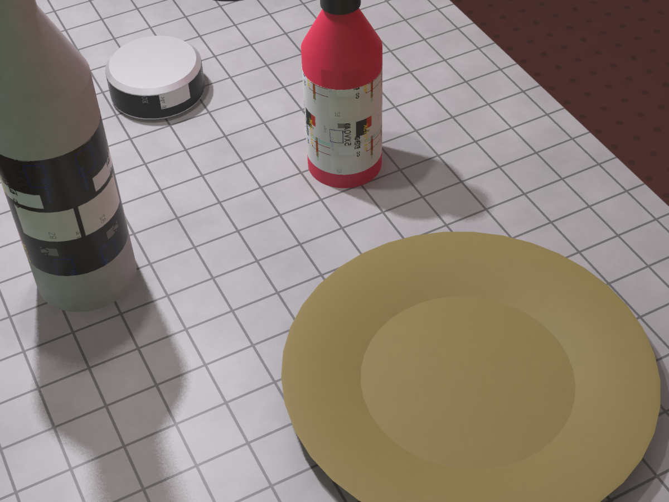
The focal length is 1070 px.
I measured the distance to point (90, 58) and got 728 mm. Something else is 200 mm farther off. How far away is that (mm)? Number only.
928
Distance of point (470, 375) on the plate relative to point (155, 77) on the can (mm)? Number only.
282
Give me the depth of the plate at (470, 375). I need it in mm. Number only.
534
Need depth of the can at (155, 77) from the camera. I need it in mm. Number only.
670
